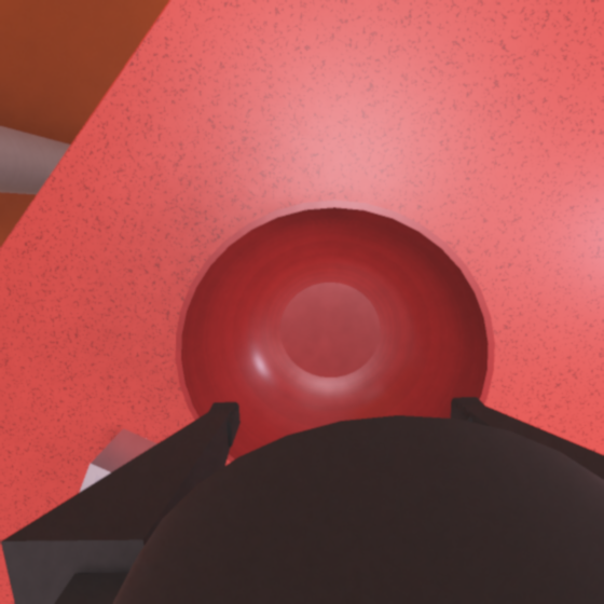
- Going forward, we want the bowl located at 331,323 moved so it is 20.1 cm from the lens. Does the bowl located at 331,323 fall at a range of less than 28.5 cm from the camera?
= Yes
